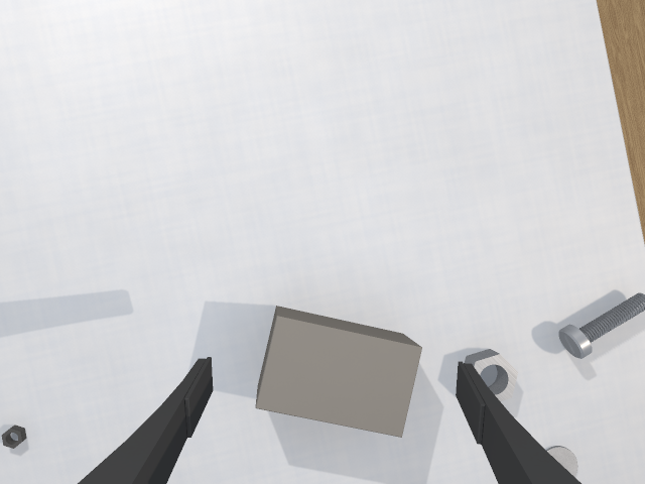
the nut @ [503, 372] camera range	28 cm
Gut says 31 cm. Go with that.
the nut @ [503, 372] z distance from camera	28 cm
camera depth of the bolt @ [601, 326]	28 cm
